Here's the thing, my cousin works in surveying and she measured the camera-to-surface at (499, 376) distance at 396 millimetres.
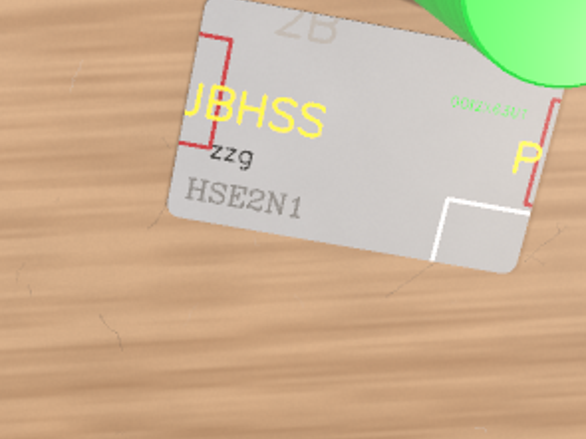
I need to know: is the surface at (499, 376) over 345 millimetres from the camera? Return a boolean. True
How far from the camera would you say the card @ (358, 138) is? The depth is 361 millimetres.
